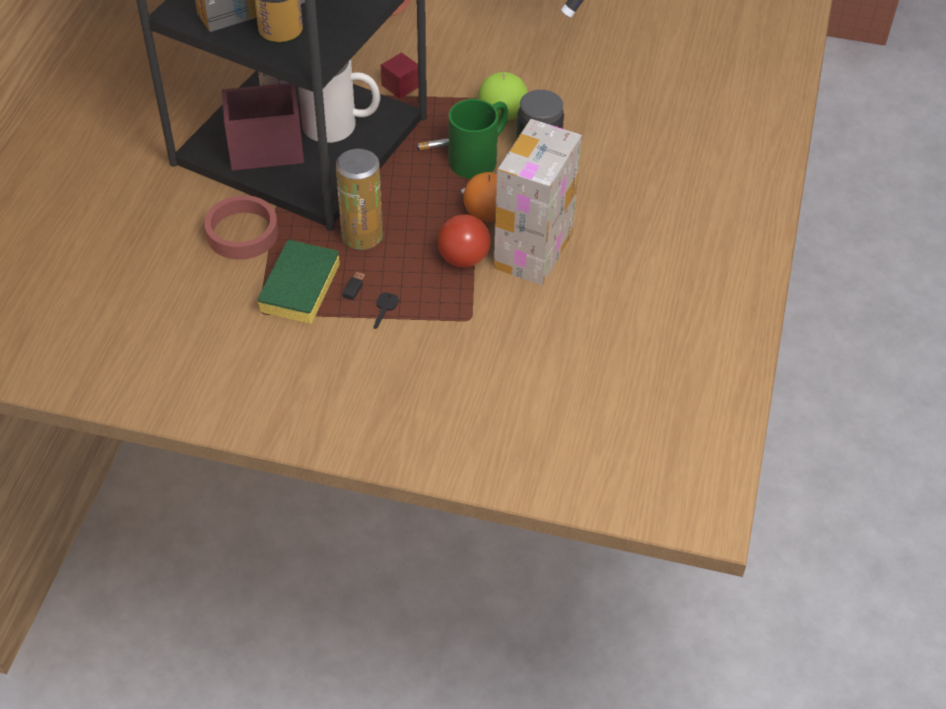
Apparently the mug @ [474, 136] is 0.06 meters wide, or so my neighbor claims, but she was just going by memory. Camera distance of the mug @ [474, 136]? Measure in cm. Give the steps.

Actual span ≈ 6.5 cm
Opposite edges: (448, 136), (497, 141)
Span in pixels = √((497 - 448)² + (141 - 136)²) = 49 px
Focal length ≈ 1440 px
Distance = focal length × actual span / span in pixels = 1440 × 6.5 / 49 = 191.0 cm
